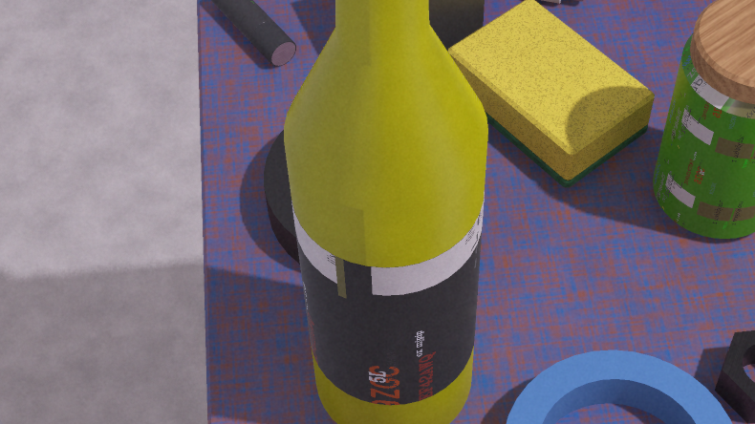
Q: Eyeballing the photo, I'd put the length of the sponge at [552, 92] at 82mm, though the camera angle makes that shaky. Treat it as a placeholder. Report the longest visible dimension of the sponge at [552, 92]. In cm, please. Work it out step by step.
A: Distance ≈ 71.1 cm
Edge pixels: (479, 29), (620, 150)
Apparent size = √((620 − 479)² + (150 − 29)²) = 186 px
Focal length ≈ 1300 px
Real size = distance × apparent size / focal length = 71.1 × 186 / 1300 = 10.2 cm
